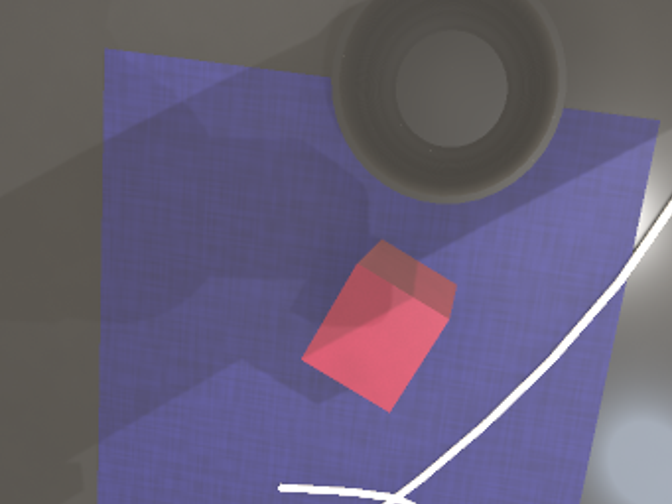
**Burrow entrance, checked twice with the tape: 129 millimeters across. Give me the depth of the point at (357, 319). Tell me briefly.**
It's about 280 millimeters away.

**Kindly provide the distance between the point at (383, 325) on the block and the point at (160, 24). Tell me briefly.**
It comes to 176 millimeters.

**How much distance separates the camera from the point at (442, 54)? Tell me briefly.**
That's 316 millimeters.

